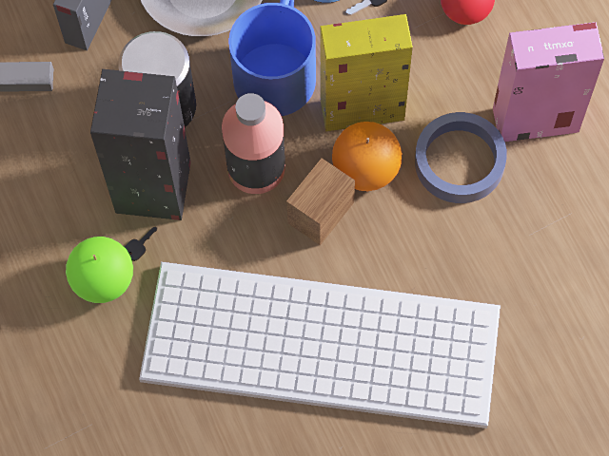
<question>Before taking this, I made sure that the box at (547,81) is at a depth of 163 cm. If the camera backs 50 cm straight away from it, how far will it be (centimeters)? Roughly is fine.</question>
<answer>213 cm</answer>
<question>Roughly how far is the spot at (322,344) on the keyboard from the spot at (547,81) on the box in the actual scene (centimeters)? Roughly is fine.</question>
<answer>35 cm</answer>
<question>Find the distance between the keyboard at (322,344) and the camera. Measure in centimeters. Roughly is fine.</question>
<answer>165 cm</answer>
